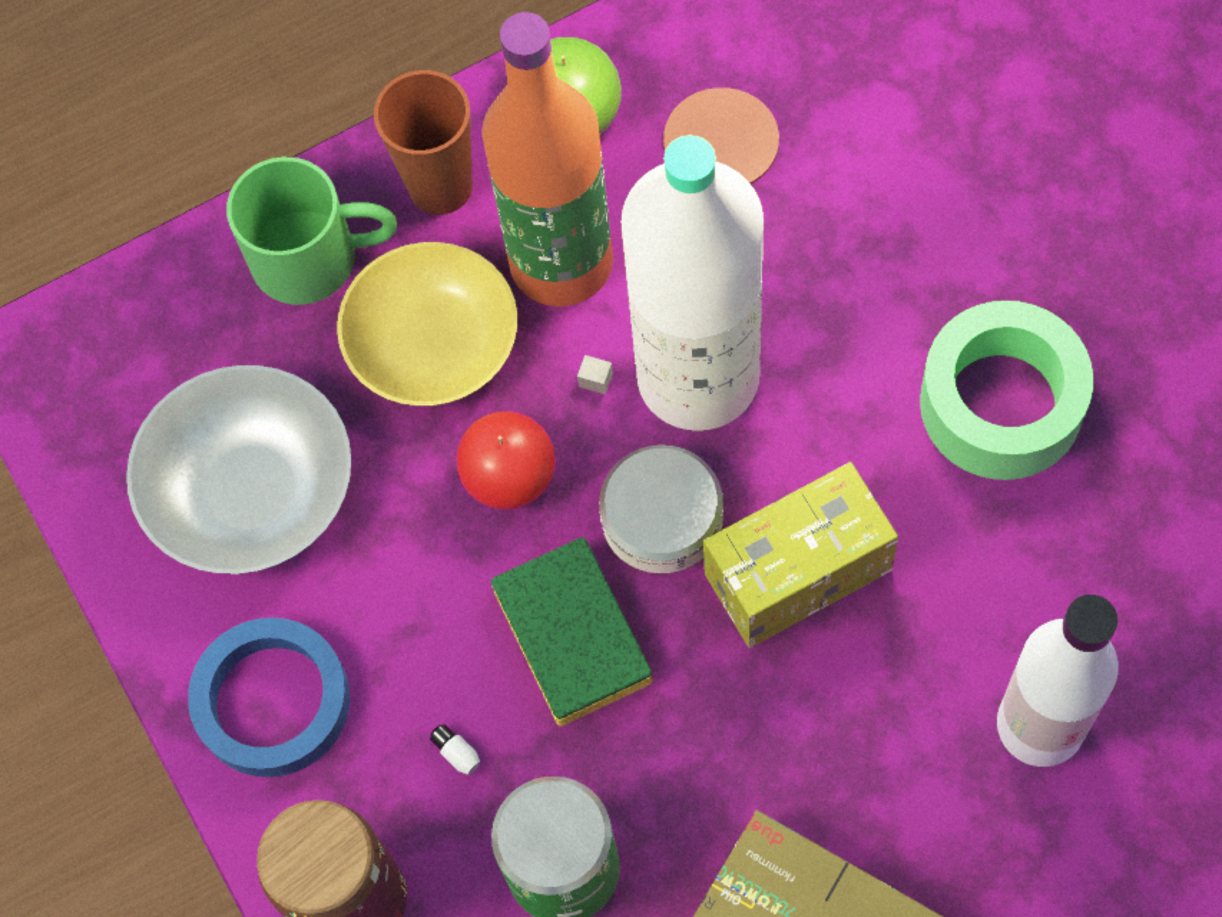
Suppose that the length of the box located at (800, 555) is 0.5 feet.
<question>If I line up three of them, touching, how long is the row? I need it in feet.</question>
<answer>1.5</answer>
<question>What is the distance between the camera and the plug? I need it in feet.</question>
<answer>6.1</answer>
